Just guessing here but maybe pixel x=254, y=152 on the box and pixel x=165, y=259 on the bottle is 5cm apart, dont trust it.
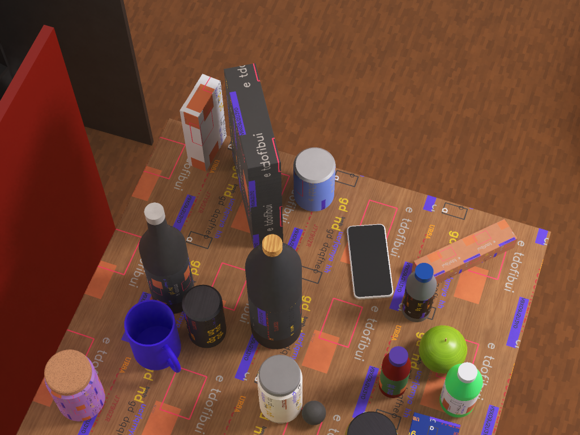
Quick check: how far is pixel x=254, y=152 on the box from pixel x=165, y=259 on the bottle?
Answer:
22cm.
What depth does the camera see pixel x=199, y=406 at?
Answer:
188cm.
